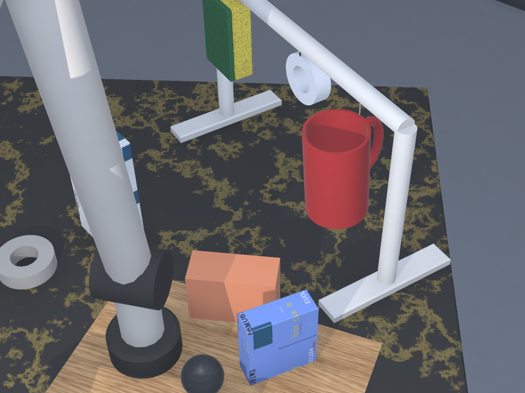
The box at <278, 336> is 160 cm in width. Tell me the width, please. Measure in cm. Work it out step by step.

160 cm can't be right, so I'll go by the picture.
Depth ≈ 80.0 cm
Edge pixels: (239, 351), (317, 323)
Size in the image = sqrt((317 - 239)^2 + (351 - 323)^2) = 83 px
Focal length ≈ 820 px
Actual size = depth * size in the image / focal length = 80.0 * 83 / 820 = 8.1 cm
